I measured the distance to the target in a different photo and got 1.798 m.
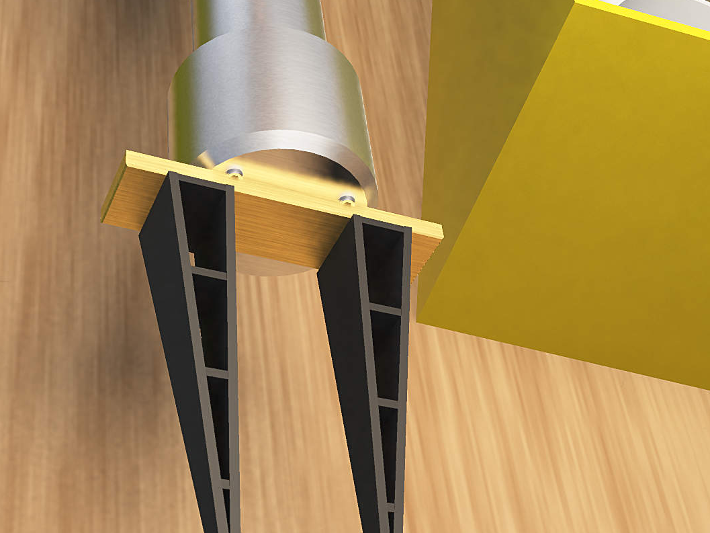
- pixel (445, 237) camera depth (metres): 0.529
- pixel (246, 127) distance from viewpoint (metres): 0.36
